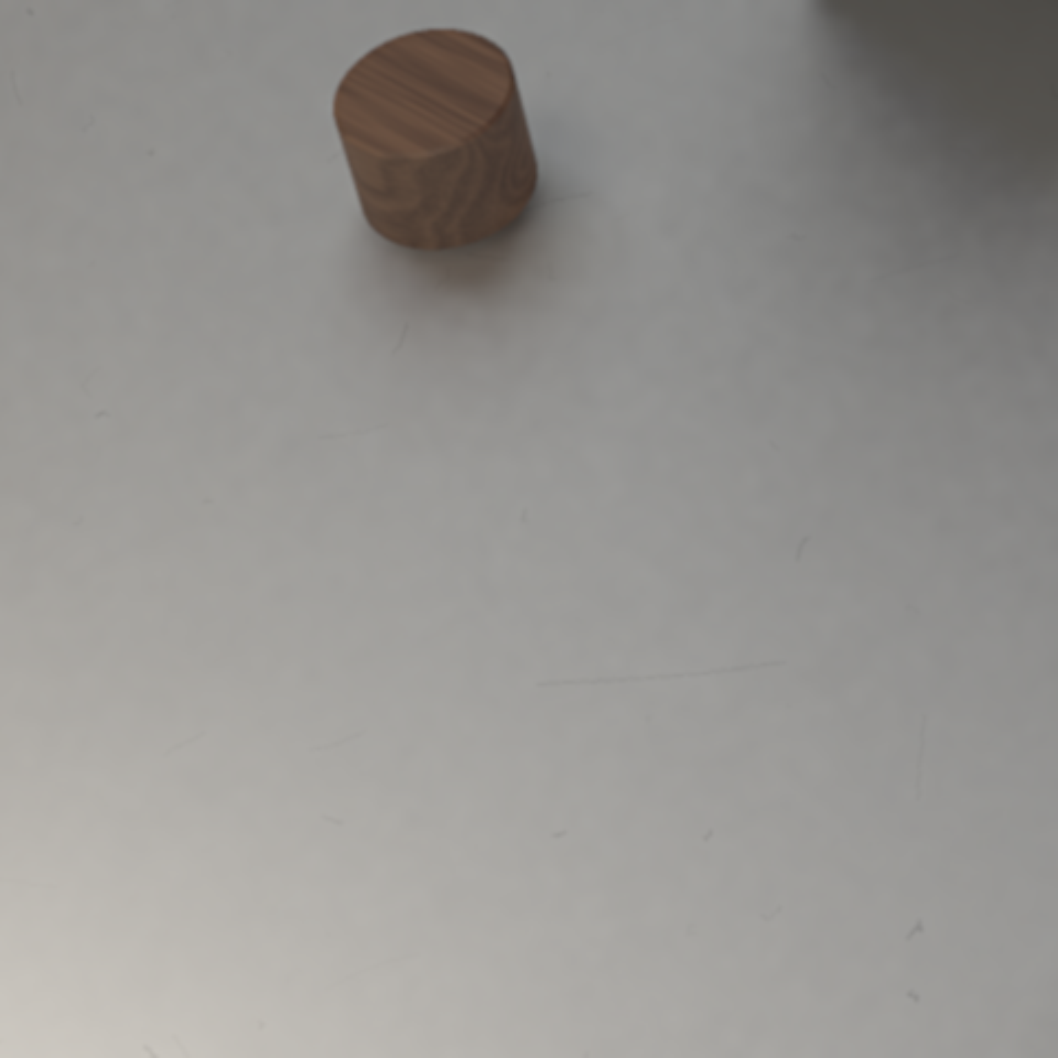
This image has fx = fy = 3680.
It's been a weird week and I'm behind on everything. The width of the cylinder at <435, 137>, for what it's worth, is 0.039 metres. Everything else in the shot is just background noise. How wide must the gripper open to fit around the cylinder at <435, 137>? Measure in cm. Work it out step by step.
Real size = 3.9 cm, as given
Answer: 3.9 cm
